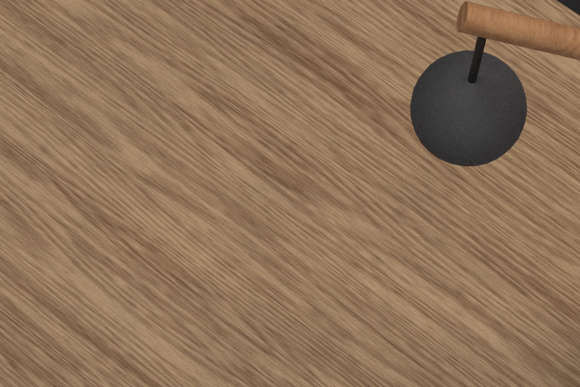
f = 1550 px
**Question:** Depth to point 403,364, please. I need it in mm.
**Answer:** 799mm

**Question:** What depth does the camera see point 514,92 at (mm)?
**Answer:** 557mm

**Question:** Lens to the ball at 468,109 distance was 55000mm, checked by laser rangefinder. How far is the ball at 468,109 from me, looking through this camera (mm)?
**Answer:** That 55000mm doesn't fit this picture. I'd estimate 550mm.

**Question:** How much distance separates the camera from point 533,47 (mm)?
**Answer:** 517mm

